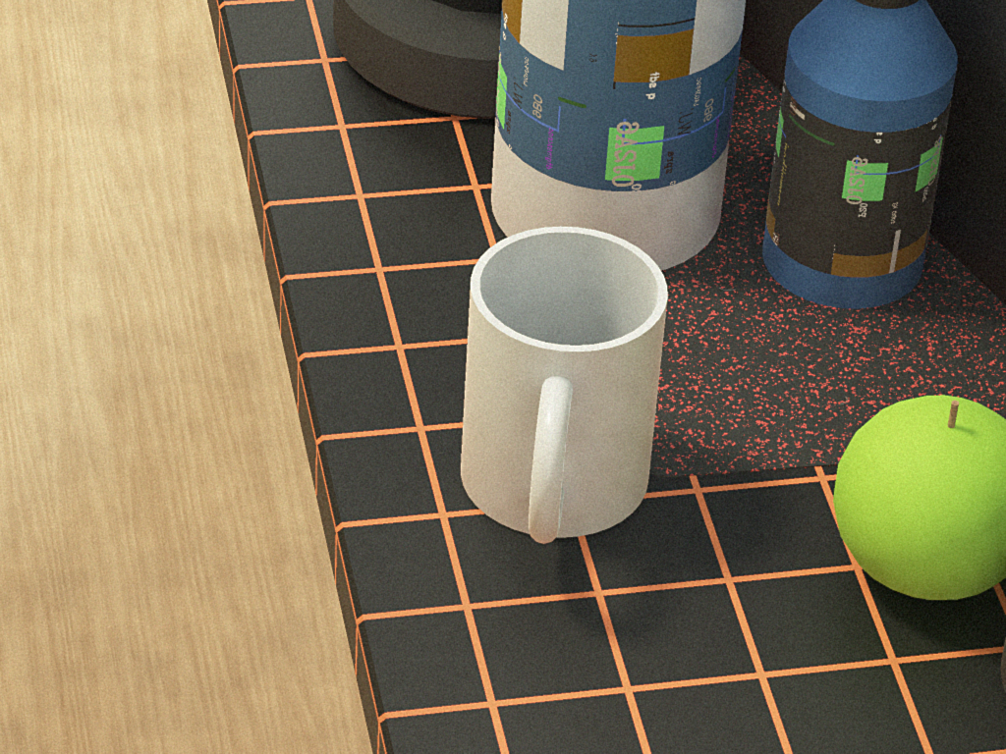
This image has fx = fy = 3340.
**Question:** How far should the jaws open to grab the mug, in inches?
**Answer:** The mug: about 2.5 inches.

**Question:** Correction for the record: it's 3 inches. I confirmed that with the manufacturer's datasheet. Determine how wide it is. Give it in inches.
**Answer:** 3 inches

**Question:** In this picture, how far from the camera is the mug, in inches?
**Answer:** That's 50.5 inches.

